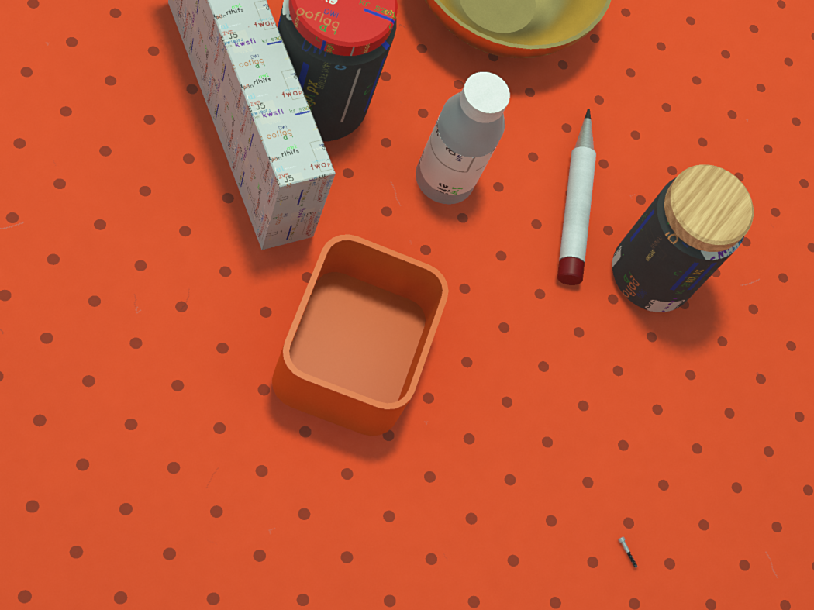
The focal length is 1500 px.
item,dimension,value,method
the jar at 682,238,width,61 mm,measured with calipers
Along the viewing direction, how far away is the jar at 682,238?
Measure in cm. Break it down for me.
Real size = 6.1 cm (your figure)
Opposite edges: (649, 206), (715, 270)
Size in the image = sqrt((715 - 649)^2 + (270 - 206)^2) = 92 px
Distance from the camera = focal length * real size / size in the image = 1500 * 6.1 / 92 = 99.5 cm
